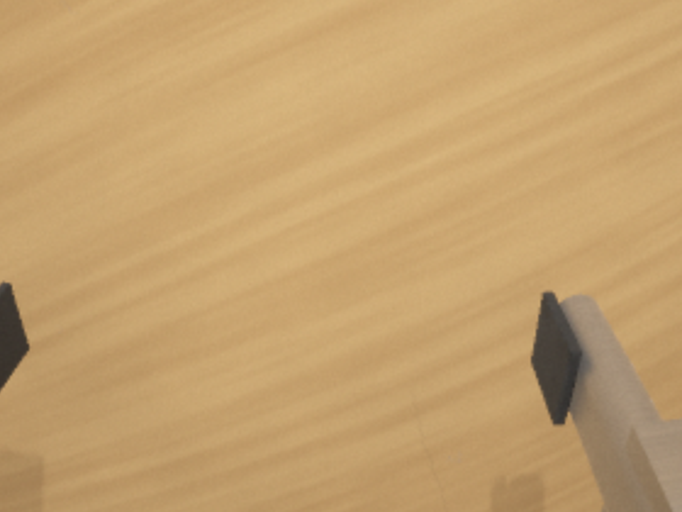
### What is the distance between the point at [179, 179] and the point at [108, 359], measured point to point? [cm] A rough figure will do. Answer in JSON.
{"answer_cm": 5}

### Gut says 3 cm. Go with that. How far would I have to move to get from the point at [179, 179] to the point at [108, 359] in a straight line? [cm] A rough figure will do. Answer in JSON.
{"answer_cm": 5}

